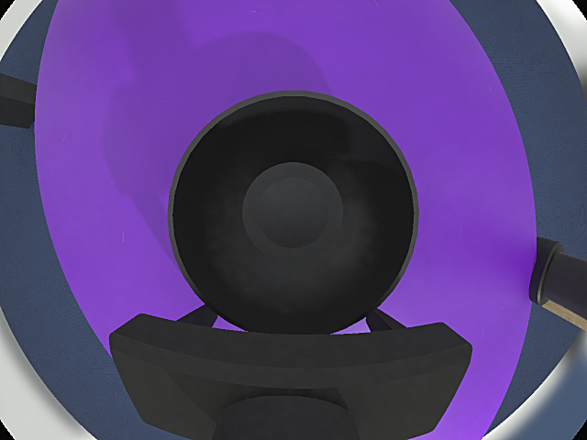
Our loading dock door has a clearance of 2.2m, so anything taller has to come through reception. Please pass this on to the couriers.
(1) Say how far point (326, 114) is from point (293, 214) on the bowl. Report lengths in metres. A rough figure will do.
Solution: Roughly 0.06m in a straight line.
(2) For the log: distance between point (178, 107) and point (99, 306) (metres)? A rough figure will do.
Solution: The distance is about 0.2m.
